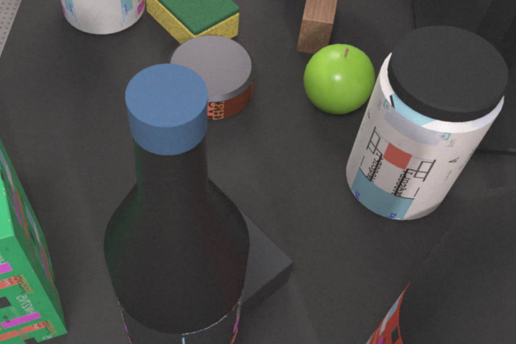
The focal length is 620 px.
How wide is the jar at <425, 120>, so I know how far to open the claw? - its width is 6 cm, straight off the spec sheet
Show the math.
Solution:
True size ~ 6.0 cm (given)
No estimate is needed, so the answer is 6.0 cm.
